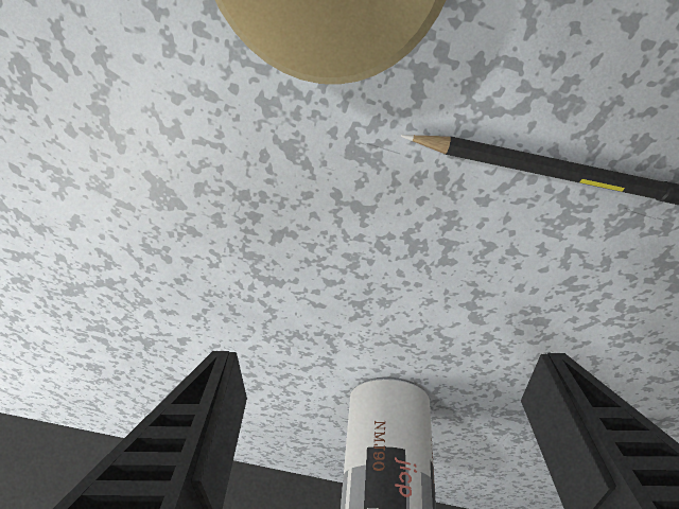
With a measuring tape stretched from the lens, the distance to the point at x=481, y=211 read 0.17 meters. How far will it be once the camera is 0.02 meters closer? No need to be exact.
That comes to 0.15 meters.

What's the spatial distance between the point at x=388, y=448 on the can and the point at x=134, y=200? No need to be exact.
It comes to 0.19 meters.

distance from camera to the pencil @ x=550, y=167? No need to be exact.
The camera is 0.15 meters from the pencil @ x=550, y=167.

